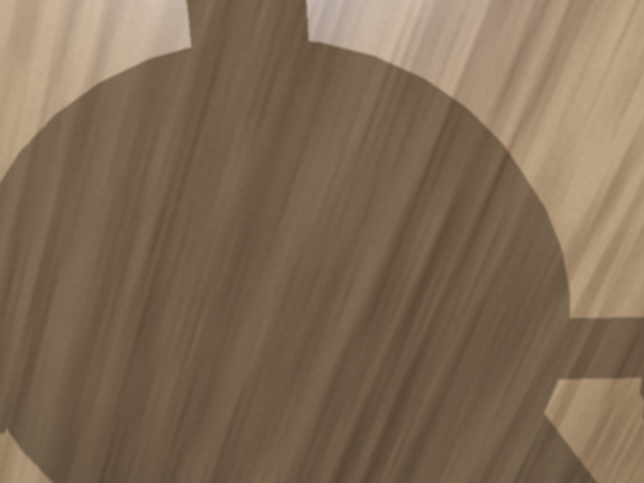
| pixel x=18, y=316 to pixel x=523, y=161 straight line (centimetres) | 8 |
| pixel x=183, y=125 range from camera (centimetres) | 15 |
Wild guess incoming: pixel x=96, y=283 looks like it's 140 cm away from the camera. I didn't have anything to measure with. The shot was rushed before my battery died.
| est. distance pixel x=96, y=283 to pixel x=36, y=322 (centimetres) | 1 |
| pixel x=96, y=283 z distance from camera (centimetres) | 16 |
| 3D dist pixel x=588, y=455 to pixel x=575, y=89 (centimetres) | 6 |
